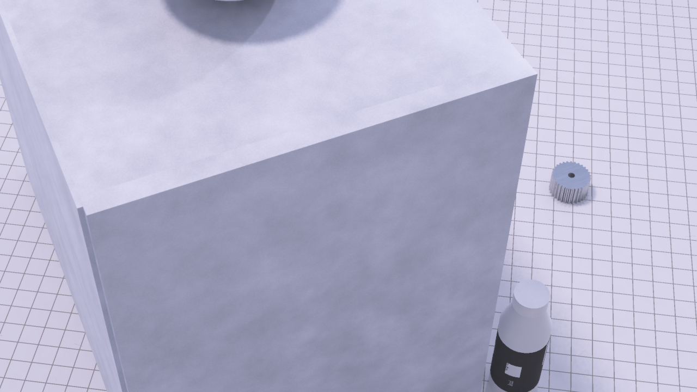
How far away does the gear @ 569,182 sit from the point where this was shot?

Around 47.2 inches

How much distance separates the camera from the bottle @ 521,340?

Around 38.6 inches

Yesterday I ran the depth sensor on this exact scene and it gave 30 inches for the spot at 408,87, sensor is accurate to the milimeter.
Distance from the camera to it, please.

30 inches

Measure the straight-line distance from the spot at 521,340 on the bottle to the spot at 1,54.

Around 19.4 inches

